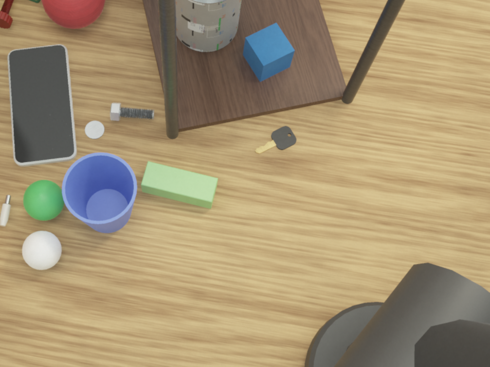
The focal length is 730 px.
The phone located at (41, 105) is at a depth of 81 centimeters.
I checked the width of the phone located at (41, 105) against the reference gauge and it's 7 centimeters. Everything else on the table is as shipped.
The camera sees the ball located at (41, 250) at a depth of 75 centimeters.
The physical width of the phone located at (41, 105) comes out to 7 centimeters.
